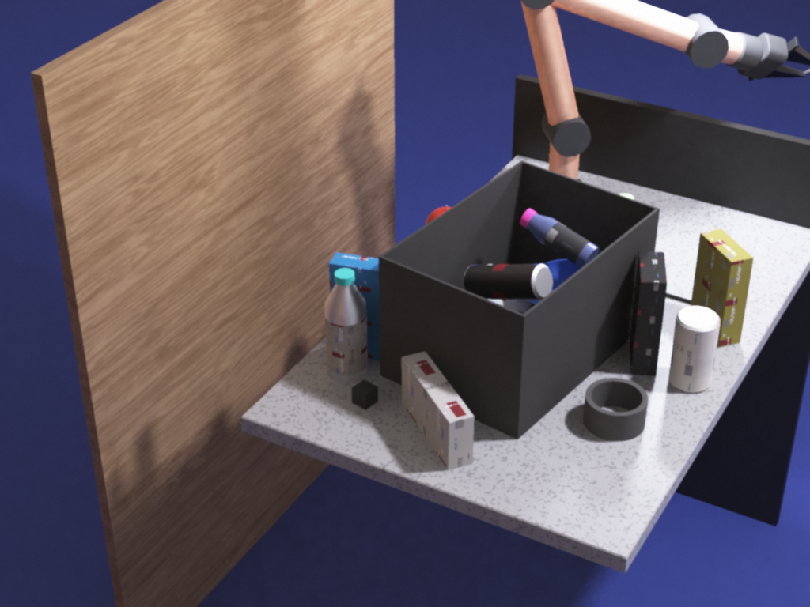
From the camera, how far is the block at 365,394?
216 cm
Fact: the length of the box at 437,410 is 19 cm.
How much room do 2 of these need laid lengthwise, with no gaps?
38 cm
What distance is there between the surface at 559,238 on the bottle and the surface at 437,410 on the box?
38 cm
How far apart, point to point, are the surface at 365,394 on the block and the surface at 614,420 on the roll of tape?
37 cm
